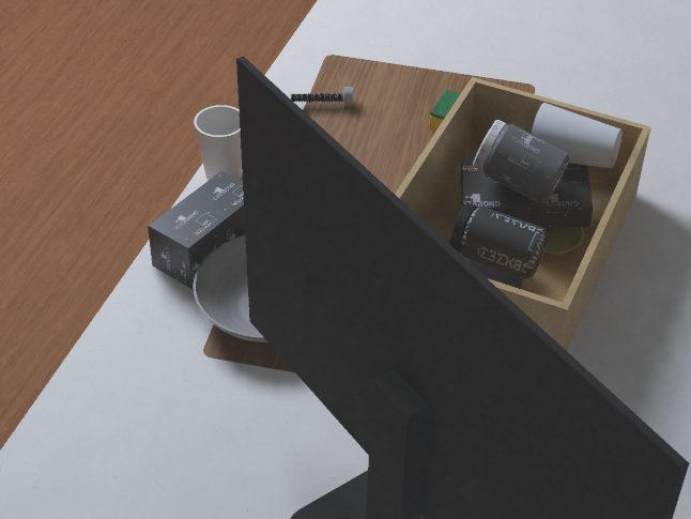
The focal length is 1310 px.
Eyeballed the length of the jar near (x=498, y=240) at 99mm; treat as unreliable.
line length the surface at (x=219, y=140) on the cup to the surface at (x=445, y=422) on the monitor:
711mm
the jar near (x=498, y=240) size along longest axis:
114mm
